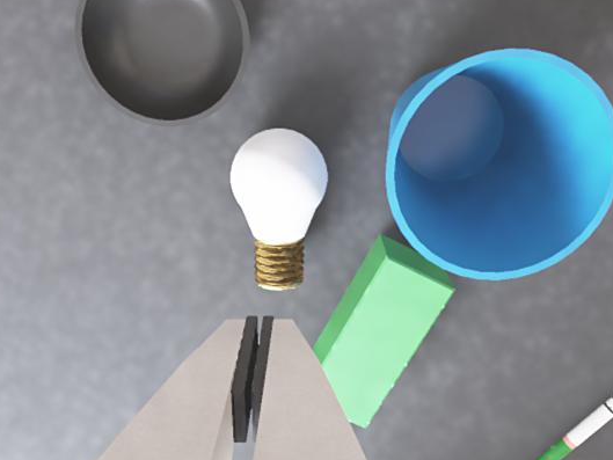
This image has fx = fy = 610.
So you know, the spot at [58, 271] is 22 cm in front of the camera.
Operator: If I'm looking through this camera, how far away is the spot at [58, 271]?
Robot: It's 22 cm, as stated.
